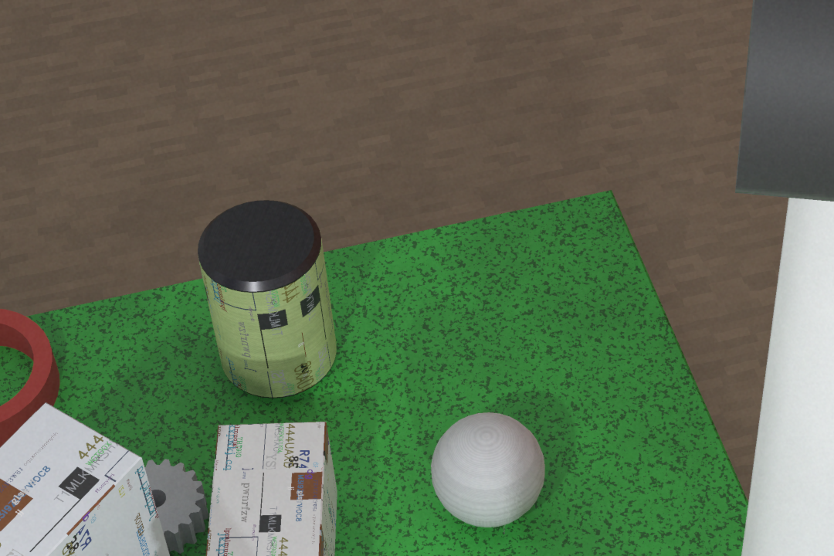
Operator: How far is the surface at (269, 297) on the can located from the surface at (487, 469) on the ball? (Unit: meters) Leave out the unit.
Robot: 0.166
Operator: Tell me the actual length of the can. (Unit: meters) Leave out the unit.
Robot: 0.125
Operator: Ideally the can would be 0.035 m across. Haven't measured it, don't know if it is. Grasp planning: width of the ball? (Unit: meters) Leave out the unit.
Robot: 0.065
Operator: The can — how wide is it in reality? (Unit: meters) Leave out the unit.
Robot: 0.072
